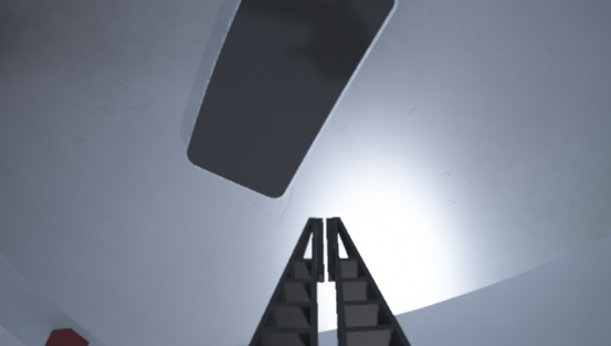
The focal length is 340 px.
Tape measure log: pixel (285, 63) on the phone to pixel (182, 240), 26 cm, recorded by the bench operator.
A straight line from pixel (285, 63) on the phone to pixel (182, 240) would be 26 cm long.
